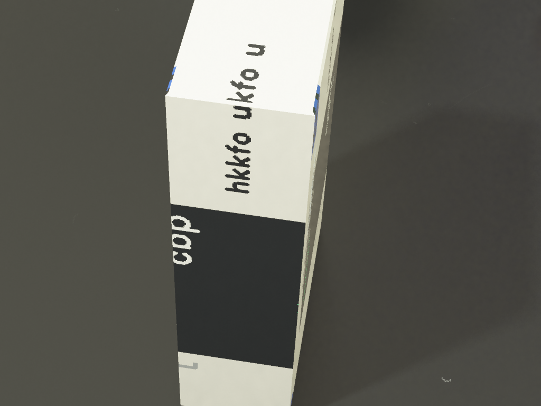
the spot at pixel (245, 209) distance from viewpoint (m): 0.34
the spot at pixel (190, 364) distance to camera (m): 0.41
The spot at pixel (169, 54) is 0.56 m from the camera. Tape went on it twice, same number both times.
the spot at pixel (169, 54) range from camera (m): 0.56
